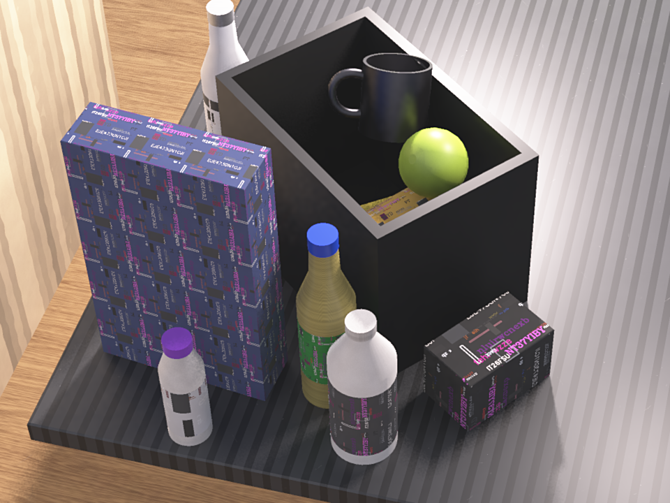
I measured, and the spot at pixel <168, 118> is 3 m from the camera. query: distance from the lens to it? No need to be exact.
3 m
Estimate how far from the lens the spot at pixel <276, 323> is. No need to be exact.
1.7 m
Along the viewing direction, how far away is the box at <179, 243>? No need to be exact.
1.6 m
